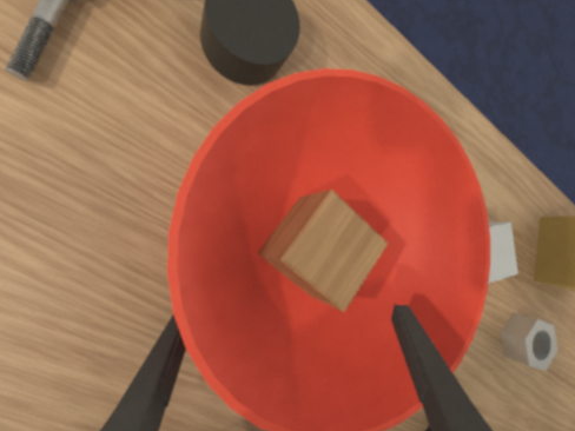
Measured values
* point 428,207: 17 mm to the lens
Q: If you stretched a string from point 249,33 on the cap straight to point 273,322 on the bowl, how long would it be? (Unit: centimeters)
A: 13.6 centimeters
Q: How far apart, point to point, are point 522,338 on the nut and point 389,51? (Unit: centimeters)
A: 21.2 centimeters
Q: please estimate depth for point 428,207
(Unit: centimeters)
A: About 17 centimeters, going by the photo. Is 17 mm a typo?
